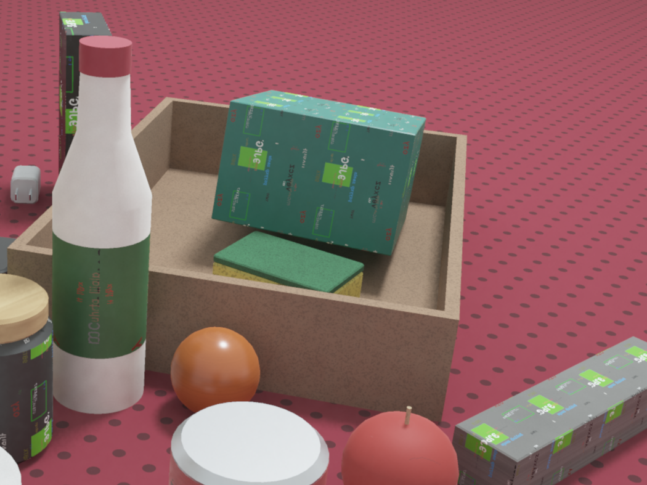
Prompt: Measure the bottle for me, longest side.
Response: 235 mm

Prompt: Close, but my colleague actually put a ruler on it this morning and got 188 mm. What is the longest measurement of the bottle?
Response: 188 mm

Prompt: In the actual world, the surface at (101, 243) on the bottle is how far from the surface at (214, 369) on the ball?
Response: 83 mm

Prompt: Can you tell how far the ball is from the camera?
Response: 513 mm

